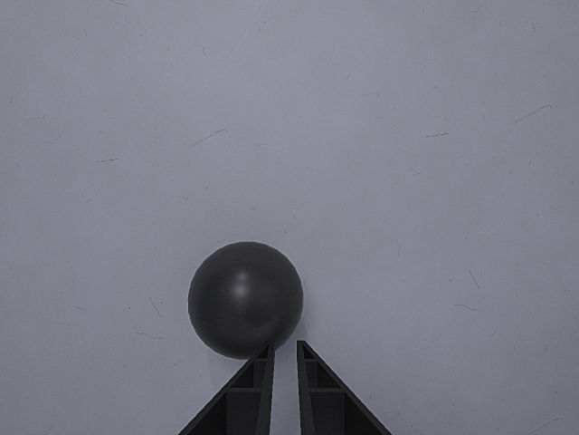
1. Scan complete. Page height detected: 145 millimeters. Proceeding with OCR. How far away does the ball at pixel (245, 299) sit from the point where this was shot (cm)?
Measured from the camera, the ball at pixel (245, 299) is 15.3 centimeters away.
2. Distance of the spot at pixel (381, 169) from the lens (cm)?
The spot at pixel (381, 169) sits 21.1 centimeters from the camera.
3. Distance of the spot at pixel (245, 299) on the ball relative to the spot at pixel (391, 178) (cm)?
In the real scene, the spot at pixel (245, 299) on the ball and the spot at pixel (391, 178) are separated by 11.7 centimeters, point to point.
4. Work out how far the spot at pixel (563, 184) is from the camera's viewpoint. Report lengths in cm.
The spot at pixel (563, 184) sits 21.5 centimeters from the camera.
